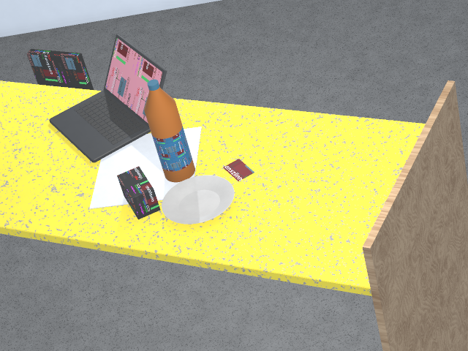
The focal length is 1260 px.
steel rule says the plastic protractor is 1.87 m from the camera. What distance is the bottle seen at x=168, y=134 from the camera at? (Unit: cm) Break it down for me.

Real size: about 8.5 cm
Opposite edges: (152, 135), (182, 125)
Apparent size = sqrt((182 - 152)^2 + (135 - 125)^2) = 32 px
Depth = focal length * real size / apparent size = 1260 * 8.5 / 32 = 334.7 cm
